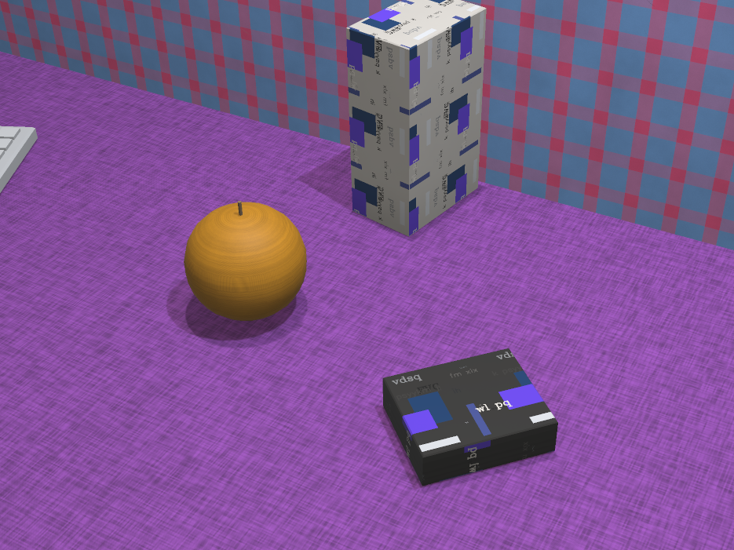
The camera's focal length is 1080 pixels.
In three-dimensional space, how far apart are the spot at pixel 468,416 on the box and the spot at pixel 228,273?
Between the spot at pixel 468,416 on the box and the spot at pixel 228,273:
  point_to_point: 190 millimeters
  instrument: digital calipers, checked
It comes to 190 millimeters.
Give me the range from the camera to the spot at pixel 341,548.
611 millimeters.
